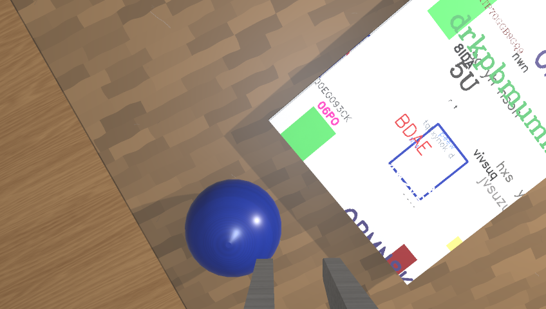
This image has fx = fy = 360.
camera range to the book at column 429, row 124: 25.9 centimetres
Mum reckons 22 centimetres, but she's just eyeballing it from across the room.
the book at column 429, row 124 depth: 25.9 centimetres
